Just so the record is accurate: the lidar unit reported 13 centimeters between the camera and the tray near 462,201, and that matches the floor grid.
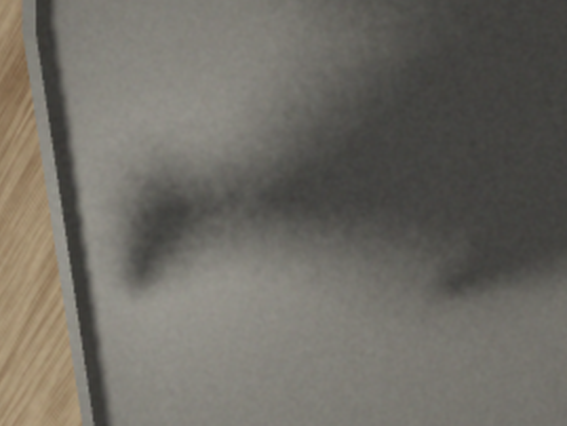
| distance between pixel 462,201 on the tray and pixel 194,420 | 8.3 centimeters. |
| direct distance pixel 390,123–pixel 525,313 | 5.5 centimeters. |
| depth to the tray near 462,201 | 13 centimeters. |
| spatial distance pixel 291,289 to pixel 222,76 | 5.2 centimeters. |
